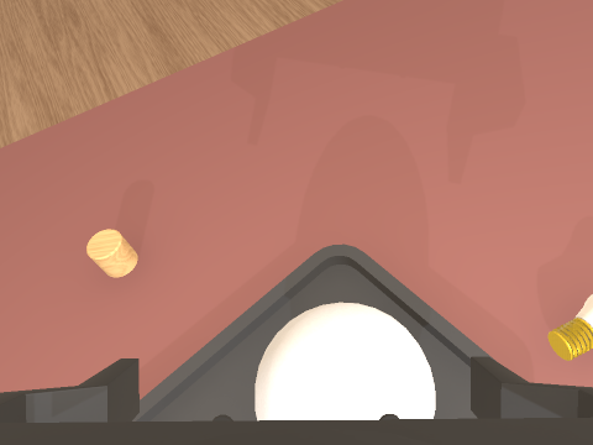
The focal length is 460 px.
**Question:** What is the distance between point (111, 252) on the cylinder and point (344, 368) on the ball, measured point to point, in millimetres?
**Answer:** Estimated: 157 millimetres.

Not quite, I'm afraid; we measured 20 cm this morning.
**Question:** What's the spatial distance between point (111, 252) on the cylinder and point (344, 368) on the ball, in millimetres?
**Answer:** You said it's 200 millimetres.

